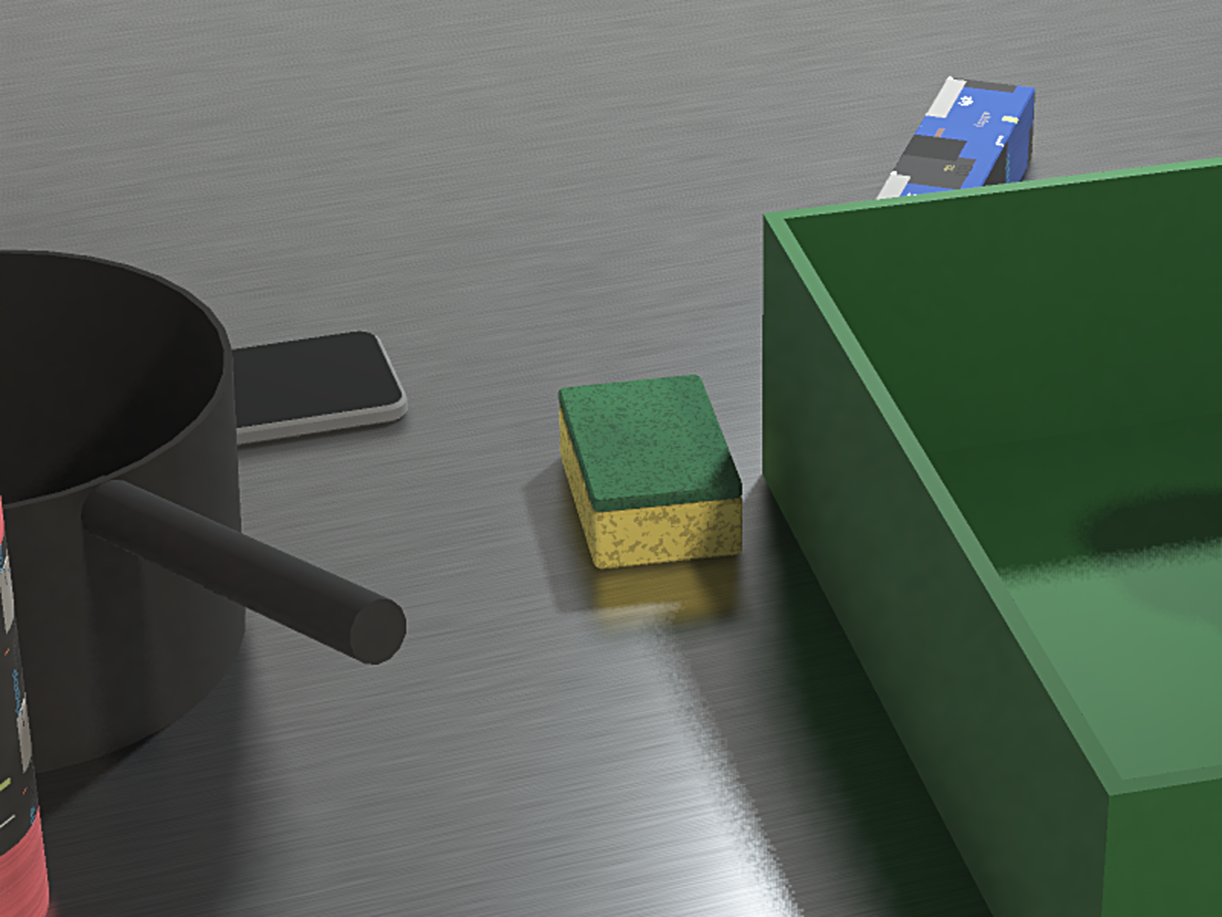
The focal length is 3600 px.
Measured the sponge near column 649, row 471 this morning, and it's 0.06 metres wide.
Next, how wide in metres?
0.06 metres.
